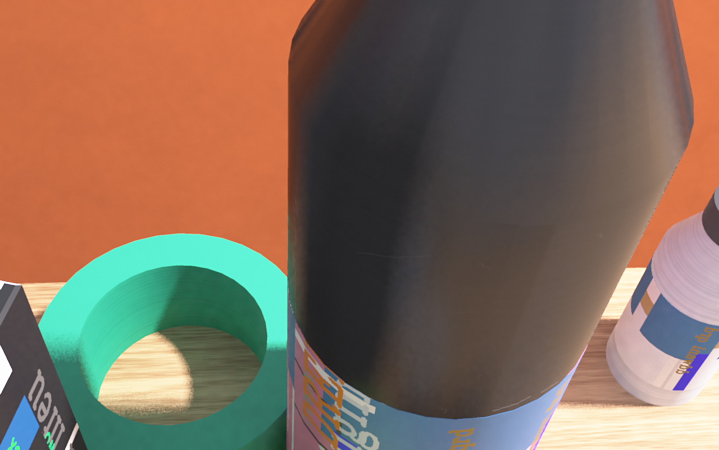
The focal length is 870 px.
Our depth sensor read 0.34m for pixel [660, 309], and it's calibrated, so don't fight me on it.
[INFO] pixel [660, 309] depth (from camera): 0.34m
